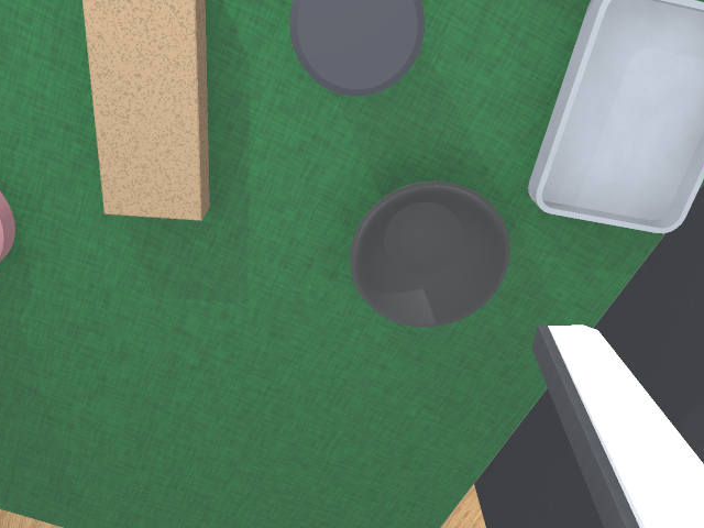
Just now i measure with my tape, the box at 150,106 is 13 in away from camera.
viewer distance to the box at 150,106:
13 in
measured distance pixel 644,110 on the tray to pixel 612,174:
1.7 in
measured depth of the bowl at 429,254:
15.7 in
